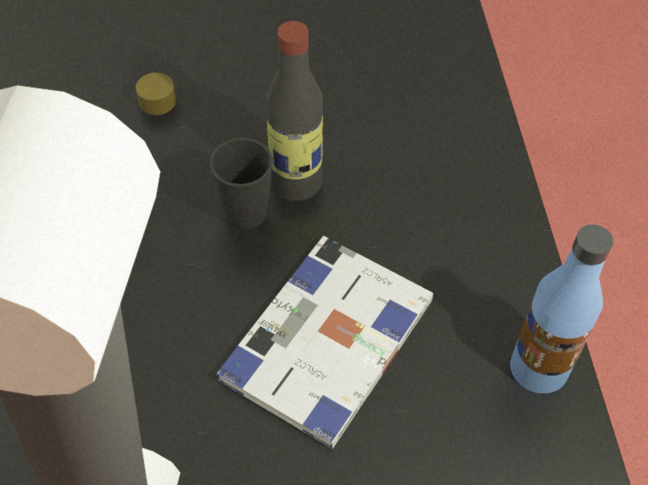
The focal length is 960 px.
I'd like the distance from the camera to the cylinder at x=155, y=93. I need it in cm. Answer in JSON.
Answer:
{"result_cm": 116.4}
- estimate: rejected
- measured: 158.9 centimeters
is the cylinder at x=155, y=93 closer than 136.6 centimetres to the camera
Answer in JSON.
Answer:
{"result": false}
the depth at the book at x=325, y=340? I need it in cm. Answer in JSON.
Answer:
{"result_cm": 134.4}
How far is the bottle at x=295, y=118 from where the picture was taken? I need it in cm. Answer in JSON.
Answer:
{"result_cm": 135.4}
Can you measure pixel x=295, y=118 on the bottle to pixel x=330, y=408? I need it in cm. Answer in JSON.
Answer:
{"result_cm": 40.8}
